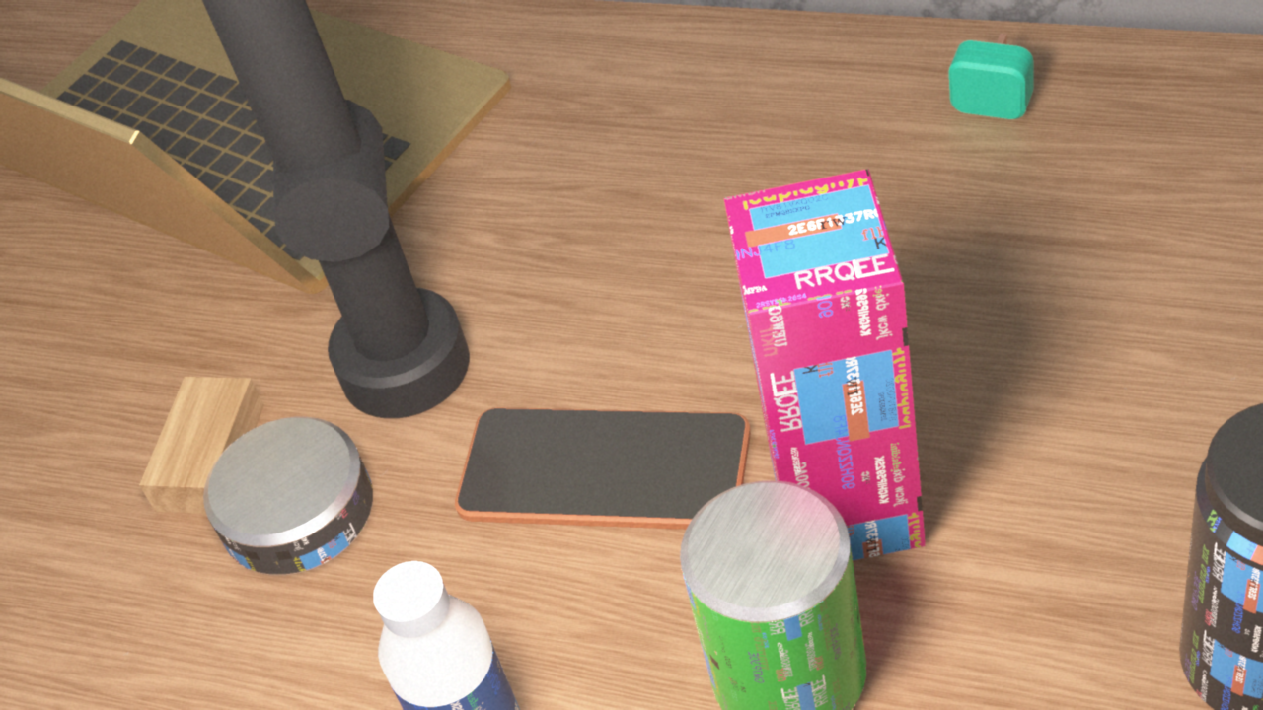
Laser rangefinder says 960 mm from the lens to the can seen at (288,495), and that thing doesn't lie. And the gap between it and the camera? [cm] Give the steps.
Distance = 96.0 cm (your figure)
No estimate is needed, so the answer is 96.0 cm.
